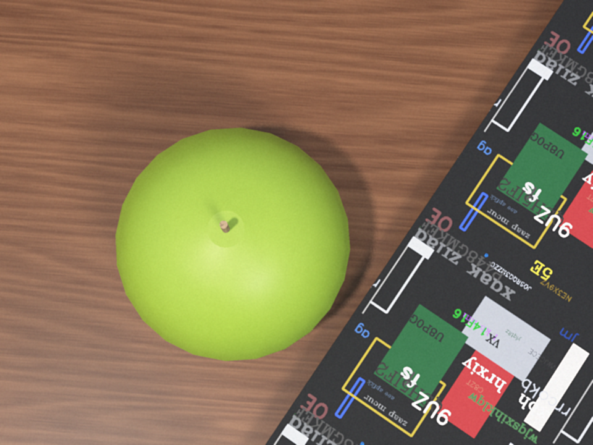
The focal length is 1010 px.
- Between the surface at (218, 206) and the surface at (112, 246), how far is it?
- 89 mm.
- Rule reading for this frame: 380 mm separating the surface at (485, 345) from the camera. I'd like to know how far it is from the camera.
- 380 mm.
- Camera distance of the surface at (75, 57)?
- 408 mm.
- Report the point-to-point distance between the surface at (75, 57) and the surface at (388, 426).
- 191 mm.
